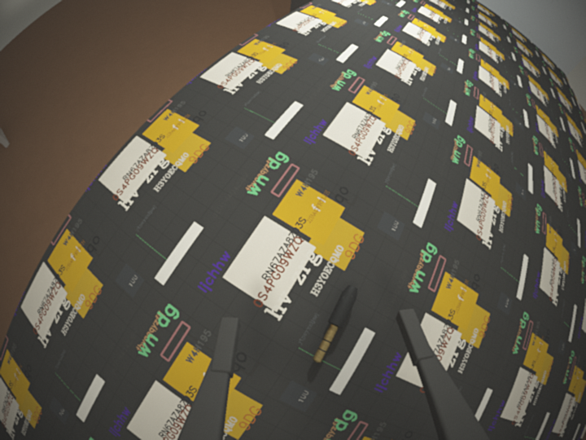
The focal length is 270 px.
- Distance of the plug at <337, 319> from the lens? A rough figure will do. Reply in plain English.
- The plug at <337, 319> has a depth from the camera of 7 inches.
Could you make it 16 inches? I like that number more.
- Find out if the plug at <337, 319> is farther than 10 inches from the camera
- no
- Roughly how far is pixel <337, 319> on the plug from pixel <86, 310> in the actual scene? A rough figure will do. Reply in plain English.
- From pixel <337, 319> on the plug to pixel <86, 310> it is 8 inches.
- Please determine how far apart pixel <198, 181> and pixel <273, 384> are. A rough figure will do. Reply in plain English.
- From pixel <198, 181> to pixel <273, 384> it is 7 inches.
